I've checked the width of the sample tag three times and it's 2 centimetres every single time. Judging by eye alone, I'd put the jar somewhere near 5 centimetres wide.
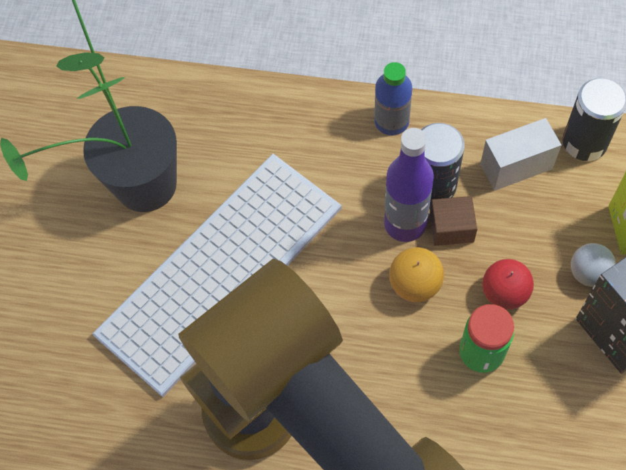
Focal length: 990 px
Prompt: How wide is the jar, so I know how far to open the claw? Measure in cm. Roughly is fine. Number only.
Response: 6

